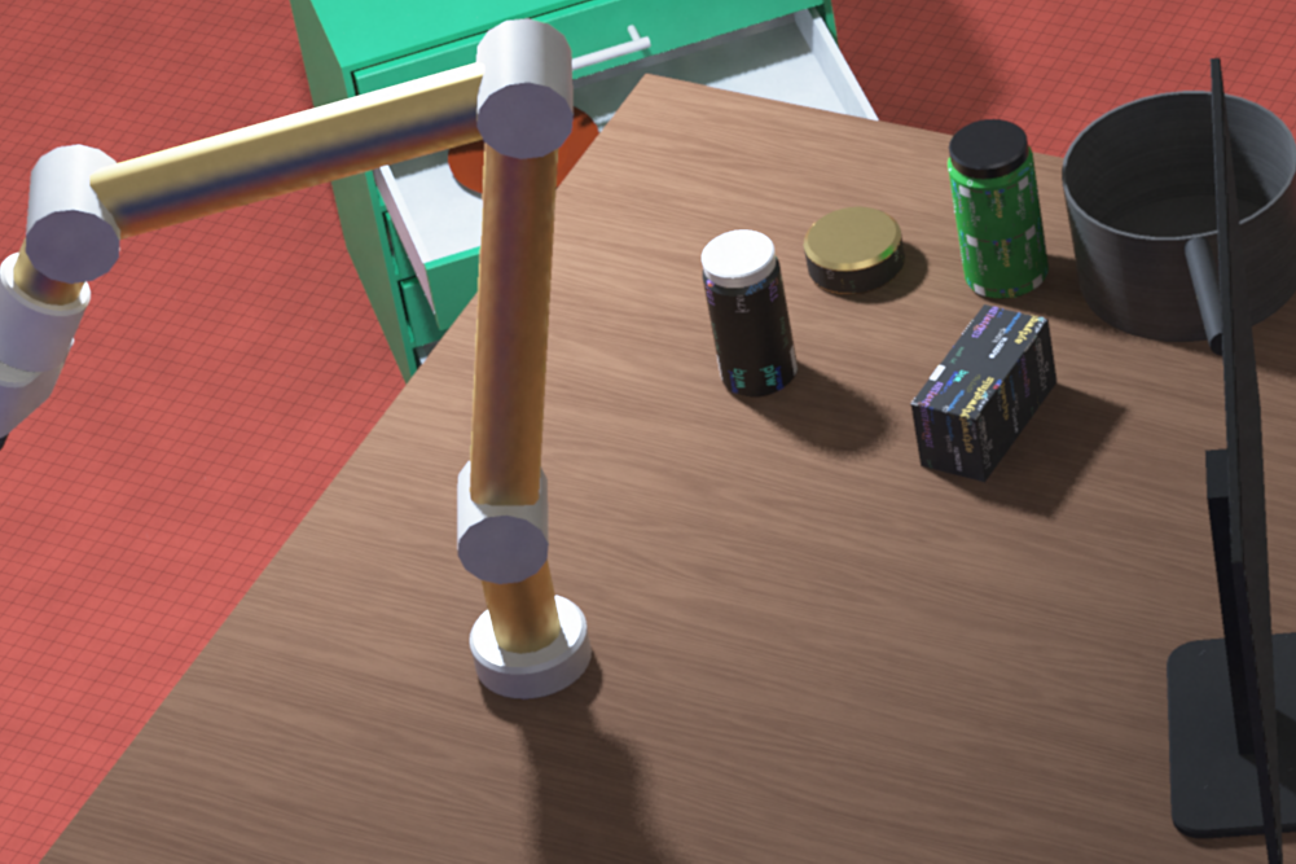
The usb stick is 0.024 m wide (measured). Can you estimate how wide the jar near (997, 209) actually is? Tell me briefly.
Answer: Approximately 0.07 m.
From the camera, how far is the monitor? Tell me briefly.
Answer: Looks like 5.14 m.
